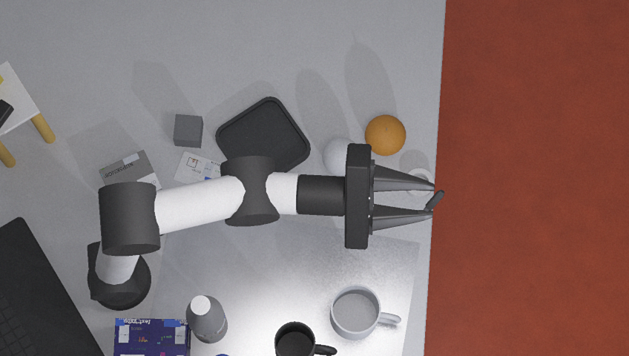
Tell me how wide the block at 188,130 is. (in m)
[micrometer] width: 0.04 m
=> 0.04 m.
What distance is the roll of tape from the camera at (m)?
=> 1.99 m.
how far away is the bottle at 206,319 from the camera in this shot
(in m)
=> 1.79 m.
